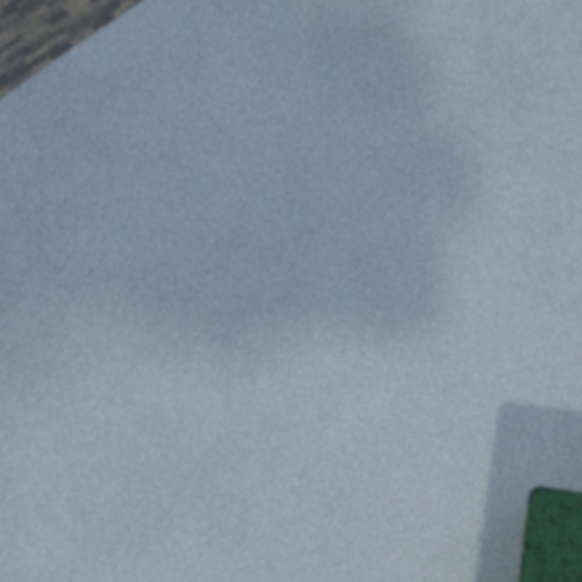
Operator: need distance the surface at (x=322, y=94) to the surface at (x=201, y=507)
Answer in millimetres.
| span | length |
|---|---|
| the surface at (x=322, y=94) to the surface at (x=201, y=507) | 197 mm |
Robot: 197 mm
